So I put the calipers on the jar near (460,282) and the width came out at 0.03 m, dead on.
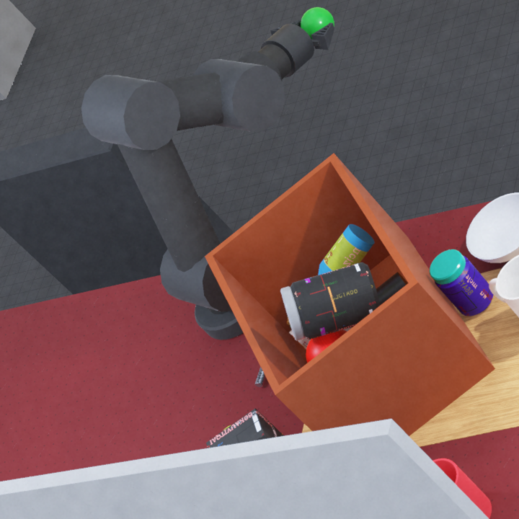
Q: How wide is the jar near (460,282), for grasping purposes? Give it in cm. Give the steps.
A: Real size = 3.0 cm (given)
Answer: 3.0 cm
